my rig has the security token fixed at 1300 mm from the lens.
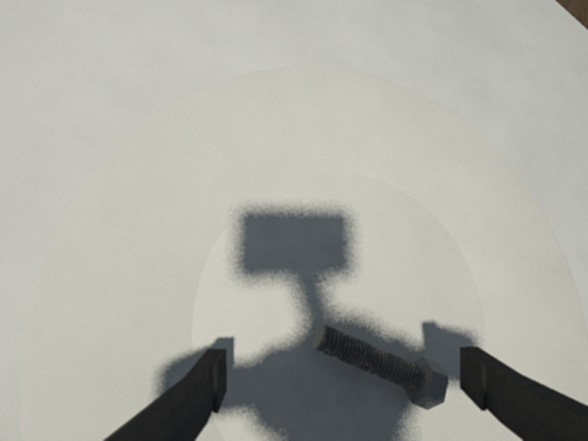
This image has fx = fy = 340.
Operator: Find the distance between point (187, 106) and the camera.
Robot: ~161 mm.
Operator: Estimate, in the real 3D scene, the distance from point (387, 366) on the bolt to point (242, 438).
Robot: ~69 mm.
